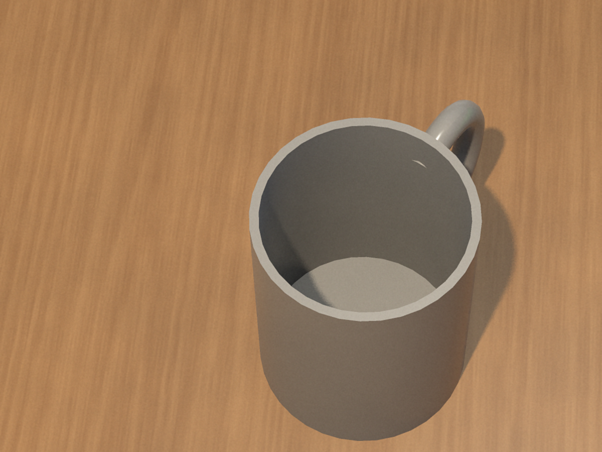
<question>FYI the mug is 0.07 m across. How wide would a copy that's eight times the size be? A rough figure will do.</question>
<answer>0.56 m</answer>
